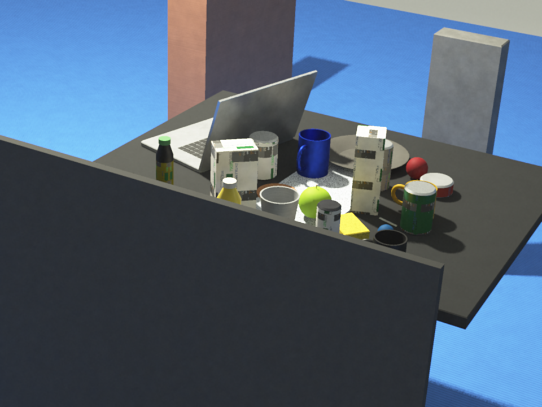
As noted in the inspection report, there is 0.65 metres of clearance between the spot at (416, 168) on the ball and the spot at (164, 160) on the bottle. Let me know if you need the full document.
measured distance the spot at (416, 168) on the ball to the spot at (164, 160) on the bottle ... 0.65 metres
